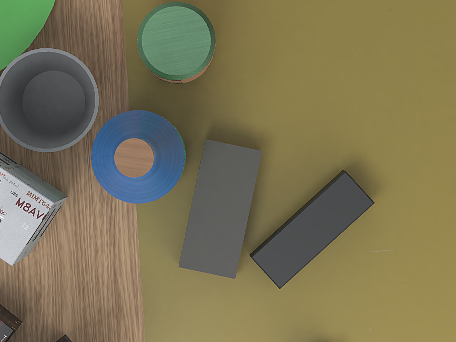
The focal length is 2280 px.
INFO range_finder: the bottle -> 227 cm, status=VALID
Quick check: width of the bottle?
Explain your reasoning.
Distance from the camera ≈ 227.0 cm (from the question)
Edge pixels: (98, 132), (177, 181)
Apparent span = √((177 - 98)² + (181 - 132)²) = 93 px
Actual span = distance from the camera × apparent span / focal length = 227.0 × 93 / 2280 = 9.3 cm
